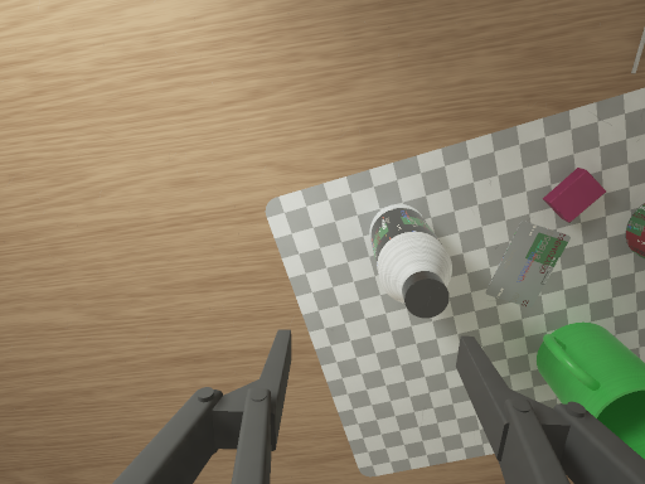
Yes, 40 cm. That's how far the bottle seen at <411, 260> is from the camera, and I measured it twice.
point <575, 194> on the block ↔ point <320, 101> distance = 34 cm.
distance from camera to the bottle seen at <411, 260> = 40 cm.
